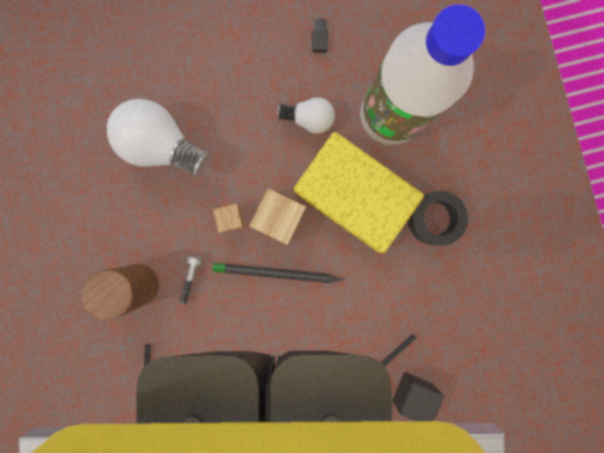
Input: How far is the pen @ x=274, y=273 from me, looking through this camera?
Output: ~35.1 cm
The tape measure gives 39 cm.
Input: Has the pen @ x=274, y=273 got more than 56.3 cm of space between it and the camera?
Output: nope
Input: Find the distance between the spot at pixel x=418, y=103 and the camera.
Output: ~28.6 cm
